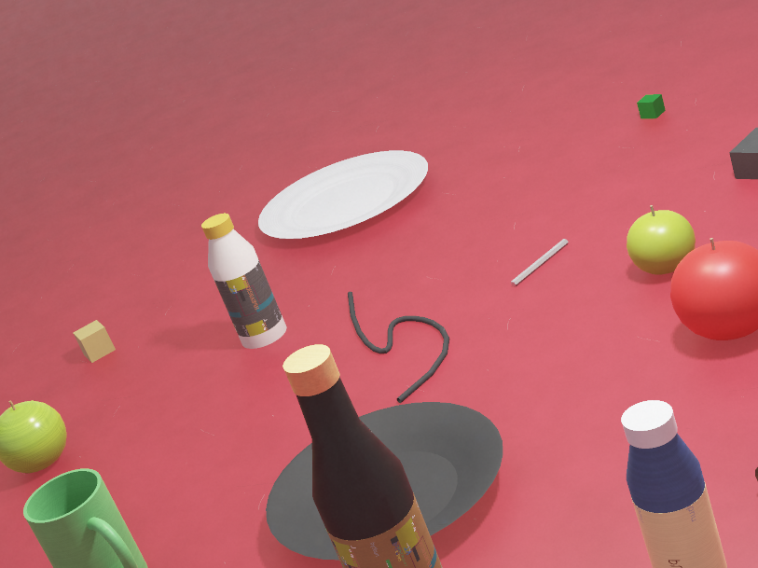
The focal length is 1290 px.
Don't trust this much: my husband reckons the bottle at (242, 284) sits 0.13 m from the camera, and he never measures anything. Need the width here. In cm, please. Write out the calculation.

Distance ≈ 130.6 cm
Edge pixels: (218, 290), (263, 270)
Size in the image = √((263 - 218)² + (290 - 270)²) = 49 px
True size = distance · size in the image / focal length = 130.6 · 49 / 1290 = 5.0 cm
